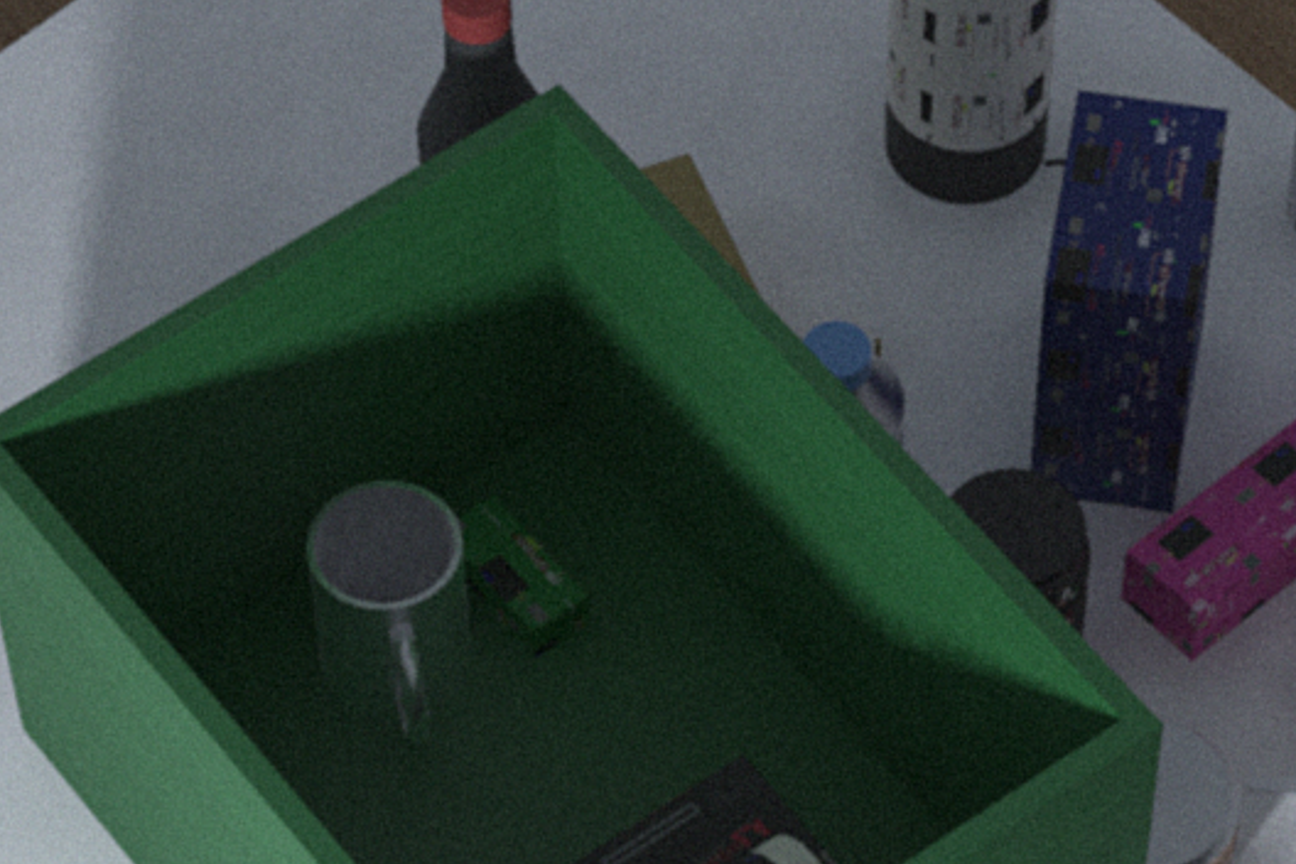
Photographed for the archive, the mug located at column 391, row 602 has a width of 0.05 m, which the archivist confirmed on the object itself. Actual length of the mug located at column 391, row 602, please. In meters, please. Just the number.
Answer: 0.08
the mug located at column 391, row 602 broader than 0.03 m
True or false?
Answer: True
